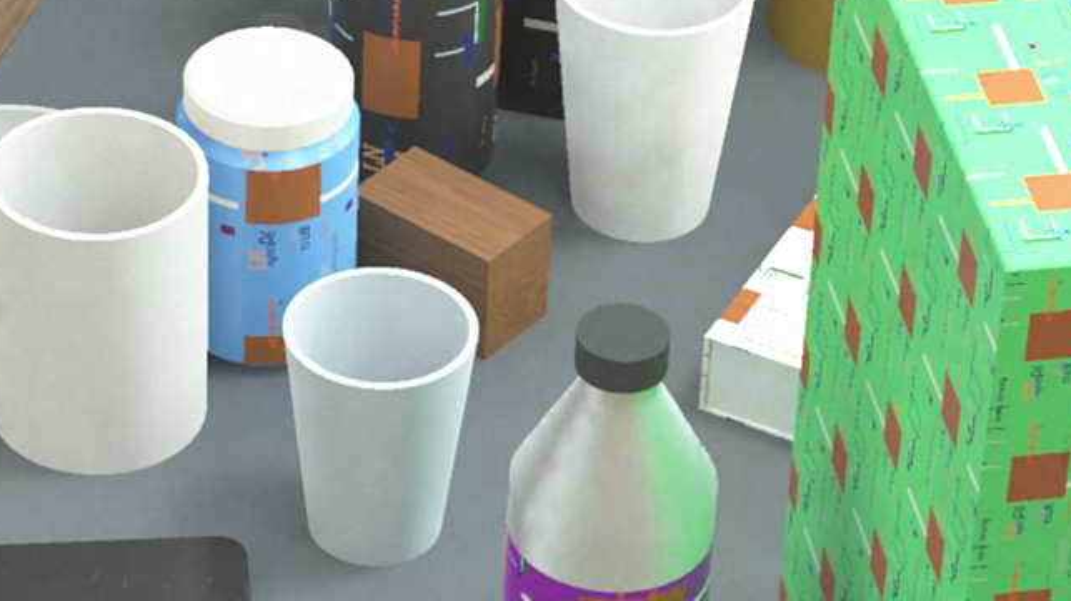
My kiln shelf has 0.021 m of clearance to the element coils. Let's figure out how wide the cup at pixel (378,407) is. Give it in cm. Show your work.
Distance from the camera ≈ 171.7 cm
Opposite edges: (295, 417), (462, 417)
Apparent span = 462 - 295 = 167 px
Focal length ≈ 4870 px
True span = distance from the camera * apparent span / focal length = 171.7 * 167 / 4870 = 5.9 cm
